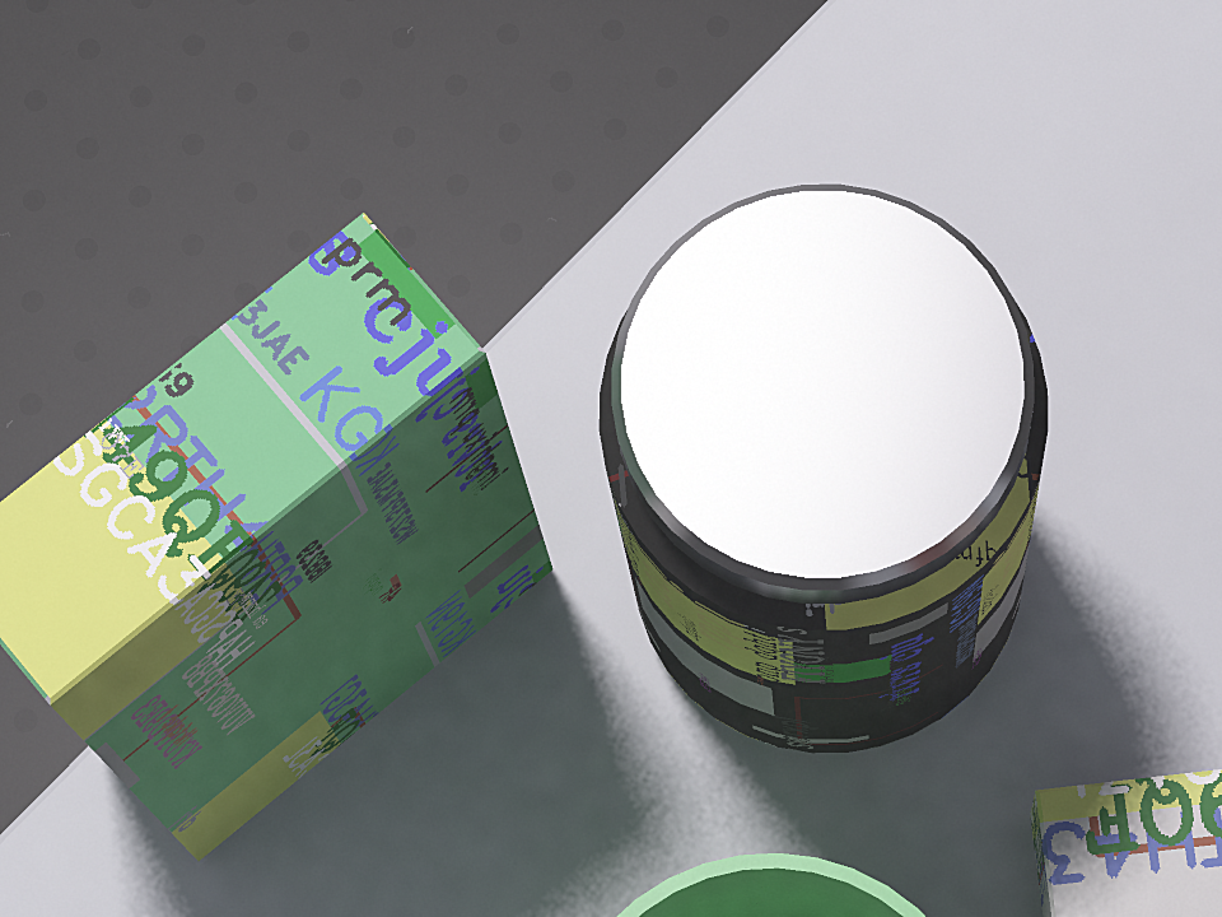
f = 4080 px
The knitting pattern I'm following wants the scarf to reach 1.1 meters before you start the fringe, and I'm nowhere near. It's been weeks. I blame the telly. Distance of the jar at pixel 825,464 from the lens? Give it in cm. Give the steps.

Physical size ≈ 8.4 cm
Edges: (599, 431), (1035, 503)
Size in pixels = √((1035 − 599)² + (503 − 431)²) = 442 px
Depth = focal length × physical size / size in pixels = 4080 × 8.4 / 442 = 77.5 cm
